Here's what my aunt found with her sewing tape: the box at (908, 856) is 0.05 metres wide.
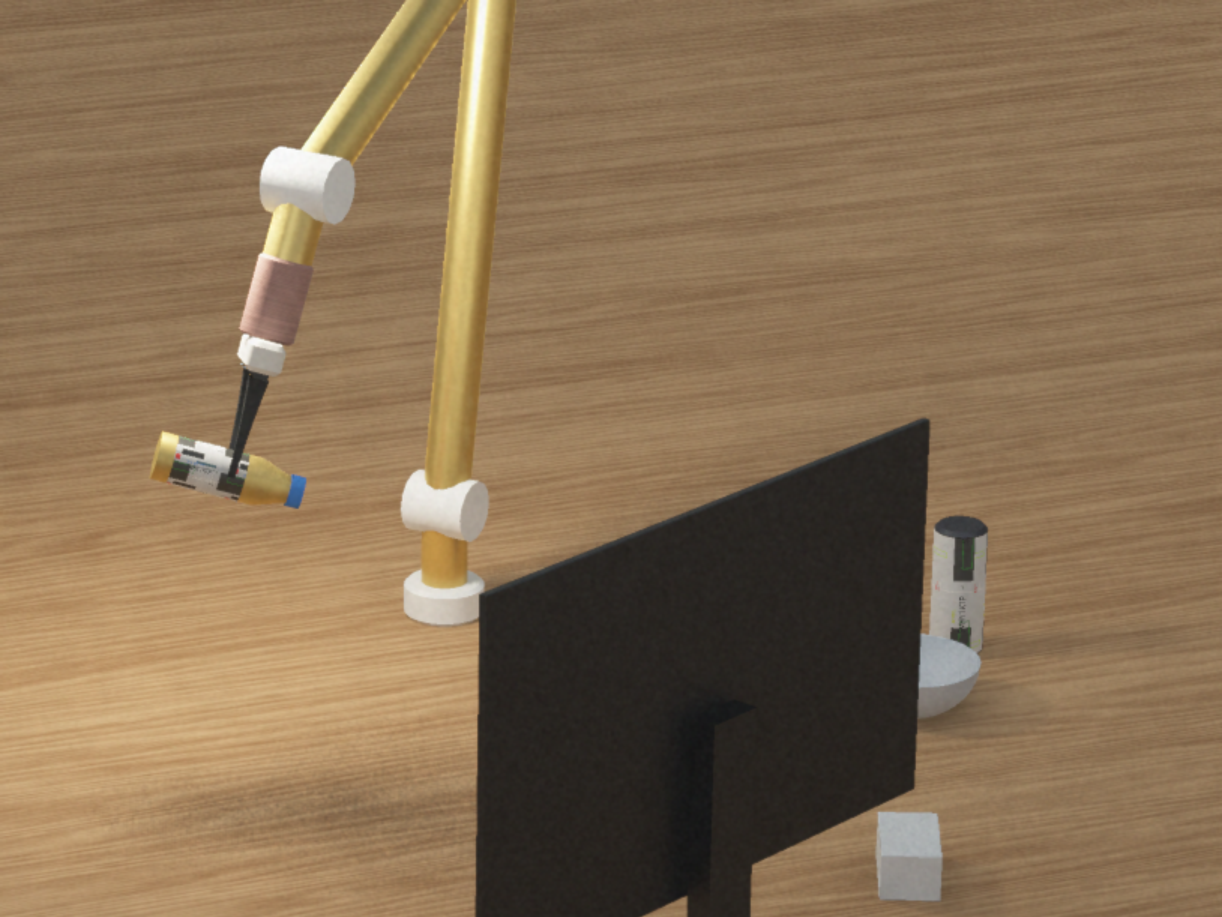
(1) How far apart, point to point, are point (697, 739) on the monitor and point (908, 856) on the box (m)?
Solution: 0.33 metres
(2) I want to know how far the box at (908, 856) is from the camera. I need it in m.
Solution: 4.53 metres
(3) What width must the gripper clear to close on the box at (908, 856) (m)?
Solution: 0.05 metres
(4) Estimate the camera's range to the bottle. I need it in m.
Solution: 4.64 metres
